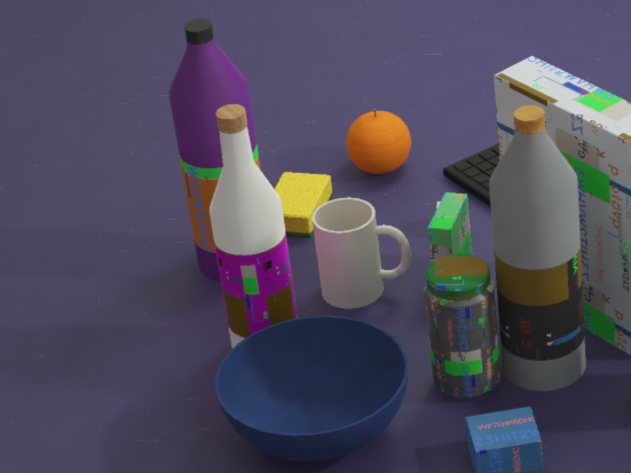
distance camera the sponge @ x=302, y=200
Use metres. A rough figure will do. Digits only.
2.5
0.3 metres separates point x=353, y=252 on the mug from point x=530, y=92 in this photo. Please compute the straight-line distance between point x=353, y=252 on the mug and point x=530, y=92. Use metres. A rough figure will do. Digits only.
0.3
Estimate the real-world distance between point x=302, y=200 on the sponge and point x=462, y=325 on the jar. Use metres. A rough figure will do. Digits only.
0.4
